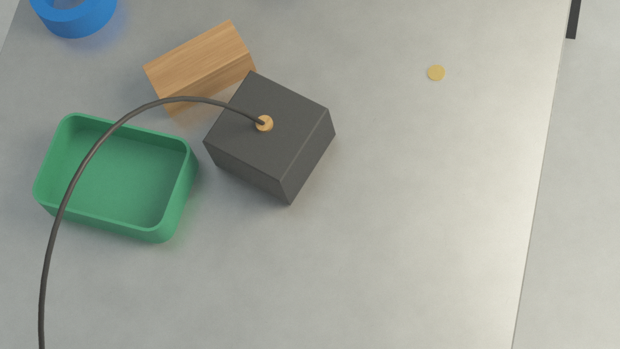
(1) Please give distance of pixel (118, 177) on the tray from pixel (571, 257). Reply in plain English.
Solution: The 3D distance between pixel (118, 177) on the tray and pixel (571, 257) comes to 0.99 m.
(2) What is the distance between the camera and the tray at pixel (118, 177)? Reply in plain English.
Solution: The tray at pixel (118, 177) sits 1.49 m from the camera.
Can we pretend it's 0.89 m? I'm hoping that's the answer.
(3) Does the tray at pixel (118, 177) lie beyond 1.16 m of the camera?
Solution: Yes
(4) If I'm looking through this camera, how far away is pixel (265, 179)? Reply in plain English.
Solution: The distance from the camera to pixel (265, 179) is 1.4 m.
